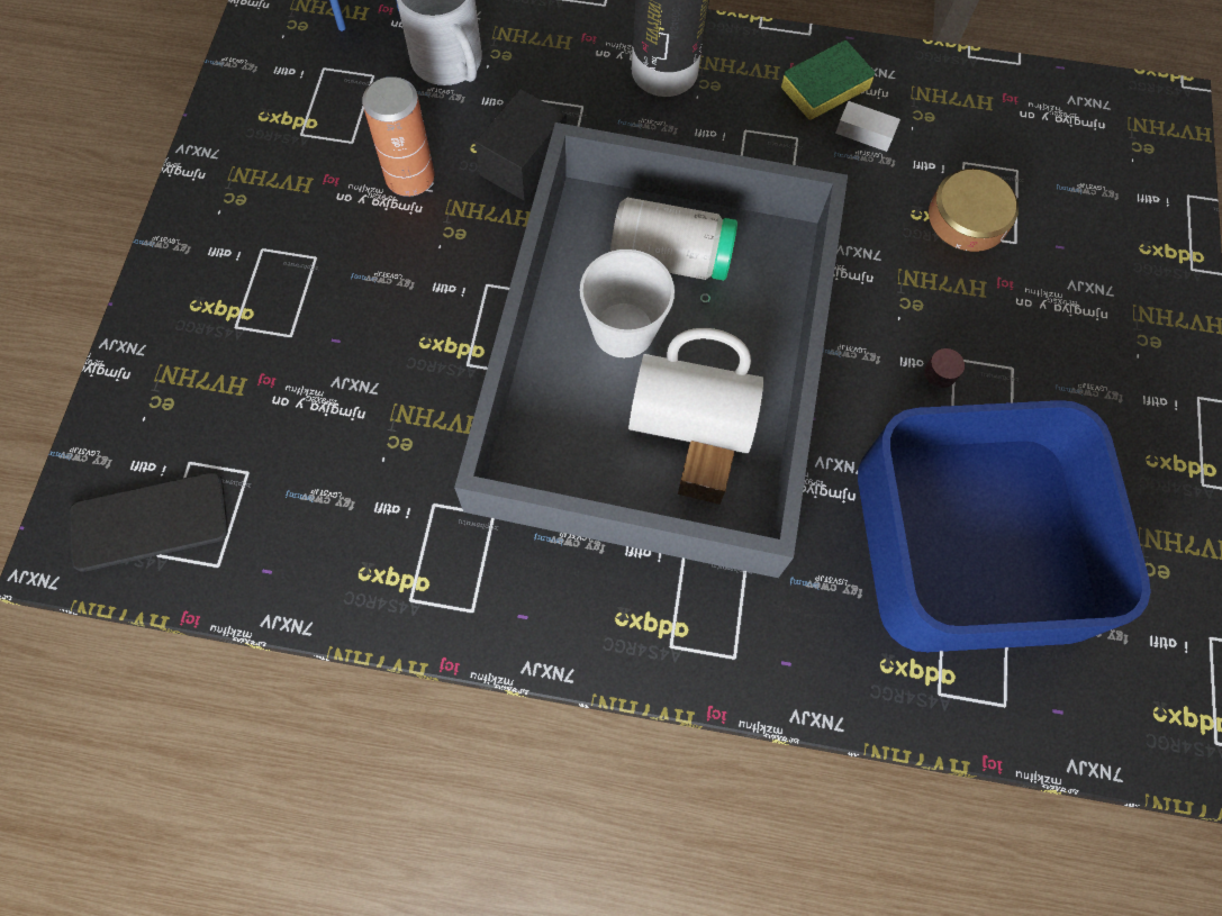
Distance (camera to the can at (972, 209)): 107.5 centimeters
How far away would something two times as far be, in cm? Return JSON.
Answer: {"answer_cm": 215}
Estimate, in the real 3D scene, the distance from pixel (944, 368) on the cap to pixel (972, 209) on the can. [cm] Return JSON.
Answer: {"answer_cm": 18.1}
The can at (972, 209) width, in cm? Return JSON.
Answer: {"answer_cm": 8.2}
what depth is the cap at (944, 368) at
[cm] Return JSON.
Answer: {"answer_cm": 101.9}
